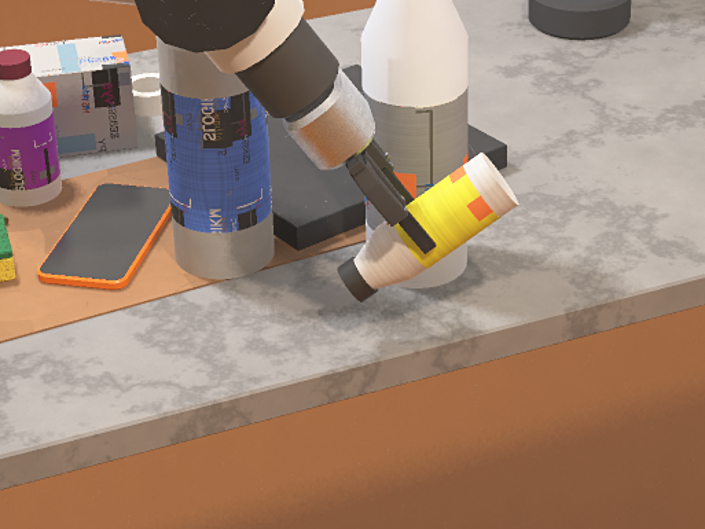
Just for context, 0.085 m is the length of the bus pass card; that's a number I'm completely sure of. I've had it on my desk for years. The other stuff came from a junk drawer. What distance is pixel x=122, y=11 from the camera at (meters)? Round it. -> Estimated at 3.4 m.
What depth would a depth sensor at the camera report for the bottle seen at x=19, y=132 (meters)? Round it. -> Its depth is about 1.5 m.
